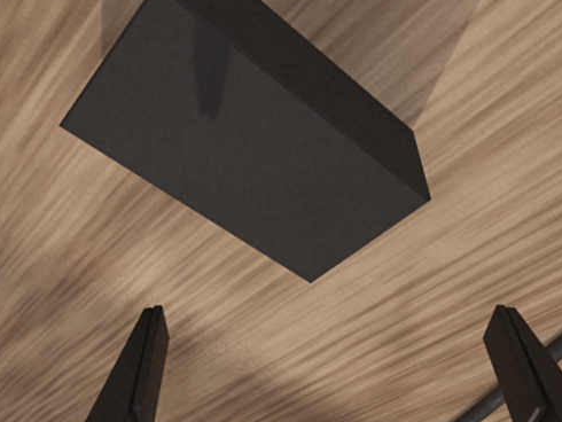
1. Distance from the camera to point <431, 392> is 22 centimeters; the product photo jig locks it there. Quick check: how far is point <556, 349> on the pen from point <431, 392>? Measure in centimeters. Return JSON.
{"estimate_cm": 5.4}
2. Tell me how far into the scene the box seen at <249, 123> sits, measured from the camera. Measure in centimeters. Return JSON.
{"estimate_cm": 10.3}
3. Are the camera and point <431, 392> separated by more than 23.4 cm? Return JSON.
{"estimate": false}
